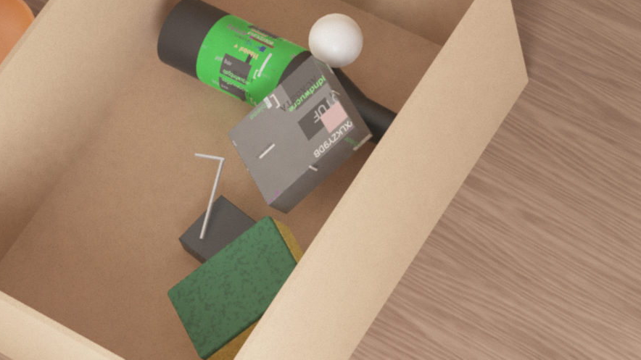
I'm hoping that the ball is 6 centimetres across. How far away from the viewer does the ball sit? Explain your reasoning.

True size ≈ 4.3 cm
Edge pixels: (313, 25), (359, 54)
Size in the image = sqrt((359 - 313)^2 + (54 - 25)^2) = 54 px
Focal length ≈ 2310 px
Depth = focal length * true size / size in the image = 2310 * 4.3 / 54 = 183.9 cm
